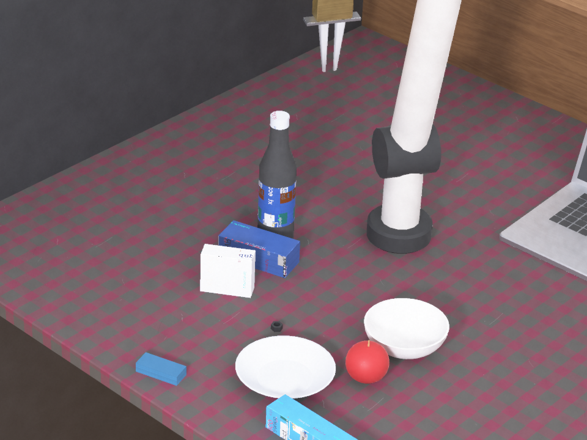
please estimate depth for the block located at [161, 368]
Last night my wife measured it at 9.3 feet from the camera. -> 9.3 feet from the camera.
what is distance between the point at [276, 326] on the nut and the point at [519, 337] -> 1.4 feet
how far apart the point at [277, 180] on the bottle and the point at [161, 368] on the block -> I get 1.5 feet.
